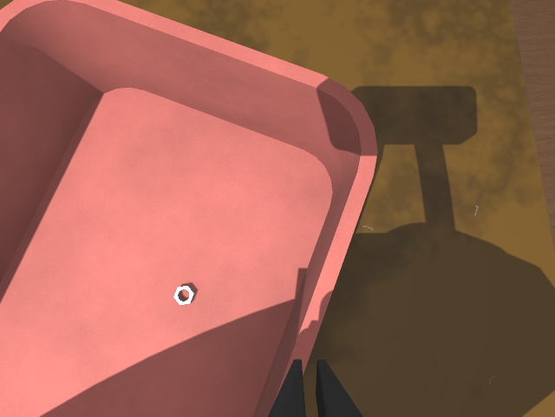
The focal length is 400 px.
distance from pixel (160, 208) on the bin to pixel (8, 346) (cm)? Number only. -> 11.1
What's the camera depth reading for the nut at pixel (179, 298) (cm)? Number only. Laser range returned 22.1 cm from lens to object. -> 22.1
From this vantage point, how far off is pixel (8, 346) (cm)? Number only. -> 22
